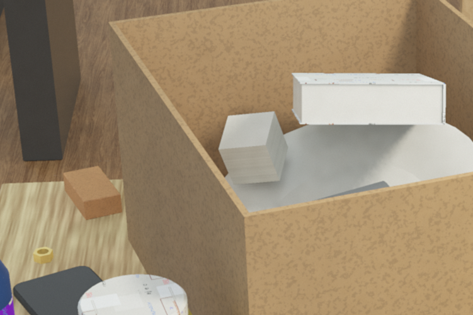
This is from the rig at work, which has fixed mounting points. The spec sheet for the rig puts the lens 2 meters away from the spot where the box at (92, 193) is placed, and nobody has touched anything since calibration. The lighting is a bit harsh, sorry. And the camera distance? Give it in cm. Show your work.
Distance = 200.0 cm (as stated)
Answer: 200.0 cm
